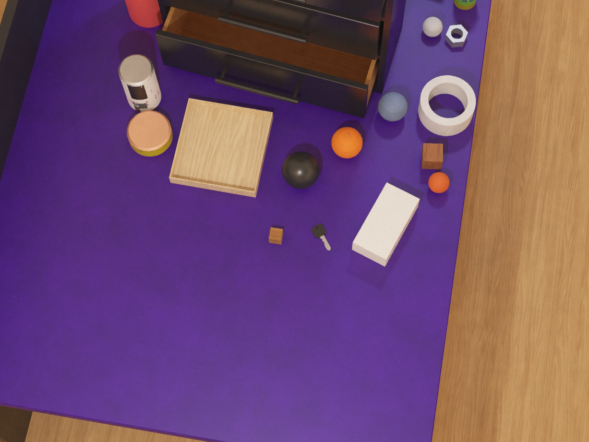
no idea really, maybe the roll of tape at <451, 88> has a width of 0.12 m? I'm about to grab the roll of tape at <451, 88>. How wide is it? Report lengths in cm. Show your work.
Depth ≈ 217.7 cm
Edges: (420, 100), (473, 111)
Span in the image = √((473 - 420)² + (111 - 100)²) = 54 px
Focal length ≈ 1140 px
Real span = depth · span in the image / focal length = 217.7 · 54 / 1140 = 10.3 cm
